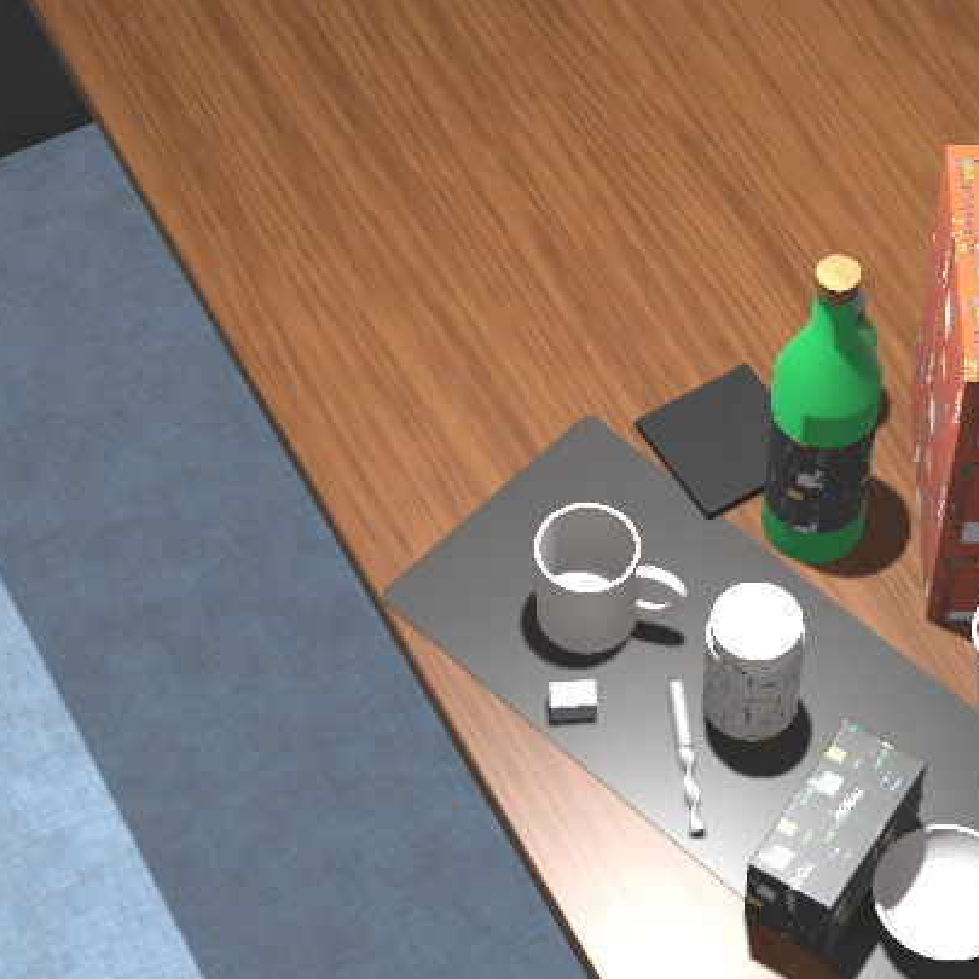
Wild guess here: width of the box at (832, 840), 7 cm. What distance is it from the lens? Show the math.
Actual size ≈ 7.2 cm
Endpoints: (787, 808), (876, 866)
Apparent size = sqrt((876 - 787)^2 + (866 - 808)^2) = 106 px
Focal length ≈ 3230 px
Distance = focal length * actual size / apparent size = 3230 * 7.2 / 106 = 219.4 cm
